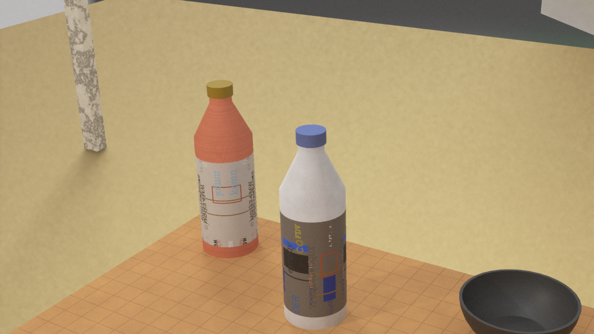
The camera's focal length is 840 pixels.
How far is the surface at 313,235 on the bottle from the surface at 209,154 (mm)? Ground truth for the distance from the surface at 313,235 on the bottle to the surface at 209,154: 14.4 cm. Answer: 144 mm
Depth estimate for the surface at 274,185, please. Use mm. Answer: roughly 2410 mm
